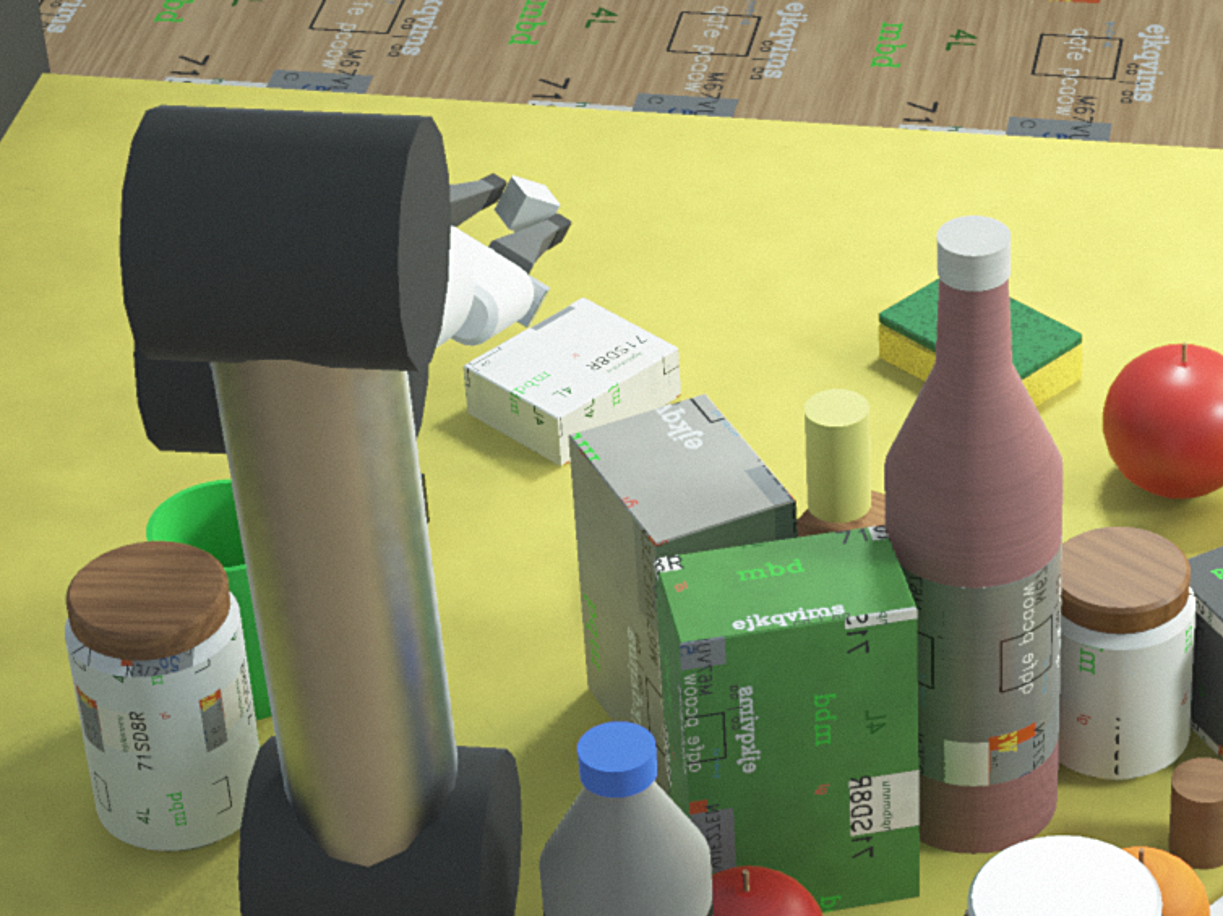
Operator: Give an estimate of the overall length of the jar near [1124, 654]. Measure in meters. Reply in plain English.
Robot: 0.11 m or so.
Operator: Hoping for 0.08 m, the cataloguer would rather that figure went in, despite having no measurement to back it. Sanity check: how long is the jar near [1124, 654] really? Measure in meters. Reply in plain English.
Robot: Around 0.11 m, longest side.
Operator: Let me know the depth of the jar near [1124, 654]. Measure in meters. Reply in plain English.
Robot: Around 1.73 m.
